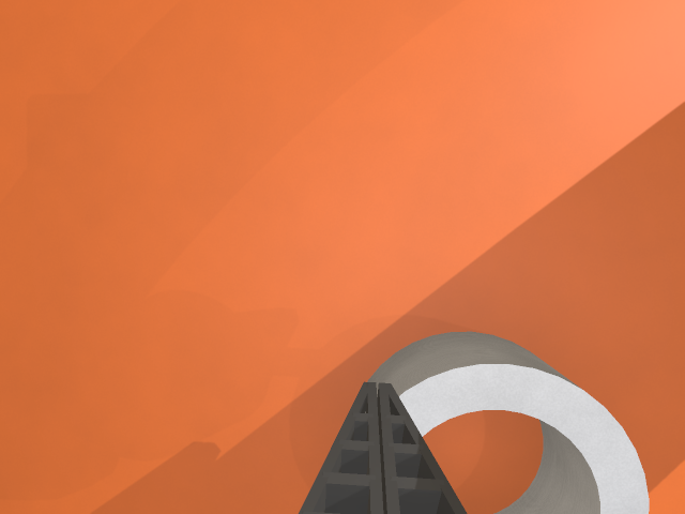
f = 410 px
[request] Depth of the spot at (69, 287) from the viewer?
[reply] 205 mm.
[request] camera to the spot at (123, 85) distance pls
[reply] 197 mm.
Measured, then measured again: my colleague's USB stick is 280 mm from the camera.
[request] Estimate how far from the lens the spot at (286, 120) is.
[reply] 194 mm.
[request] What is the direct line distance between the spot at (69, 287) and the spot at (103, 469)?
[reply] 94 mm.
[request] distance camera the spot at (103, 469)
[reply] 210 mm.
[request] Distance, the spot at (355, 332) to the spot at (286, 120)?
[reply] 106 mm.
